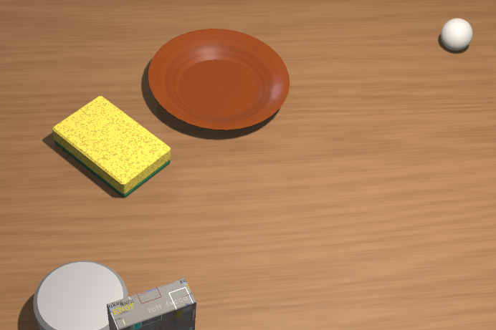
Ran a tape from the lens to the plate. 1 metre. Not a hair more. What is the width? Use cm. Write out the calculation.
Distance from the camera = 100.0 cm (as stated)
Endpoints: (148, 79), (289, 79)
Size in the image = 289 - 148 = 141 px
Focal length ≈ 830 px
Real size = distance from the camera · size in the image / focal length = 100.0 · 141 / 830 = 17.0 cm
